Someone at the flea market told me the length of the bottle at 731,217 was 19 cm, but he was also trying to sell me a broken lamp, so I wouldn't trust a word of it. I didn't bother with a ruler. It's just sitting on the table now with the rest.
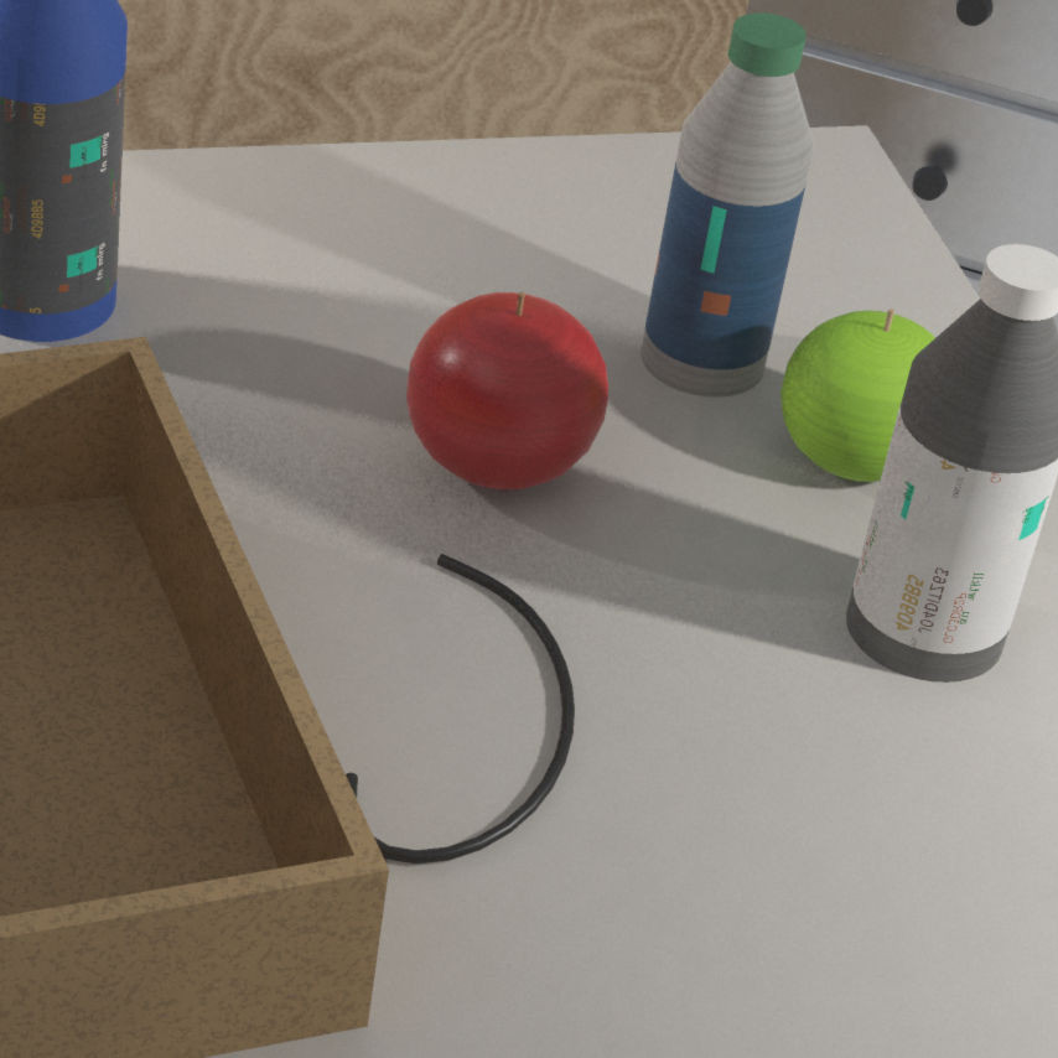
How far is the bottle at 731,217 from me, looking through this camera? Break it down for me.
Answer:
Physical size ≈ 17.2 cm
Opposite edges: (693, 394), (774, 15)
Size in the image = √((774 − 693)² + (394 − 15)²) = 388 px
Focal length ≈ 2790 px
Distance = focal length × physical size ÷ size in the image = 2790 × 17.2 ÷ 388 = 123.7 cm
